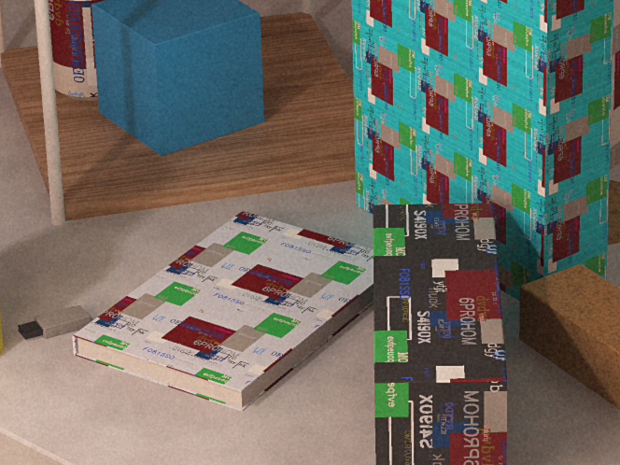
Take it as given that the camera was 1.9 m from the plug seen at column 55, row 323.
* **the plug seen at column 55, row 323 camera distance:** 1.9 m.
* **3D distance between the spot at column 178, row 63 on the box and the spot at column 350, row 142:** 0.14 m.
